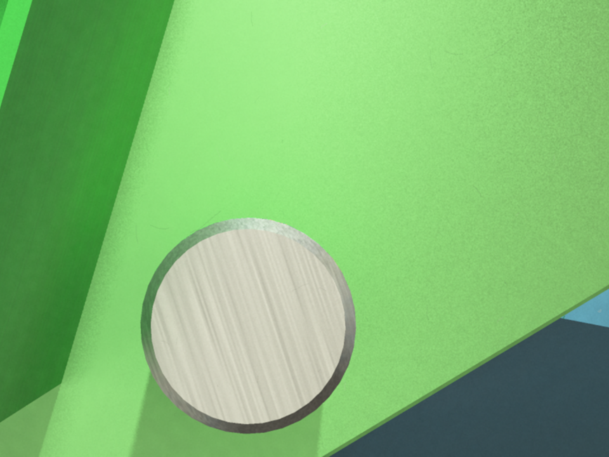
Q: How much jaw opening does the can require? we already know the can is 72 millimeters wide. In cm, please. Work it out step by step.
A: Real span ≈ 7.2 cm (from the question)
So the width is 7.2 cm.
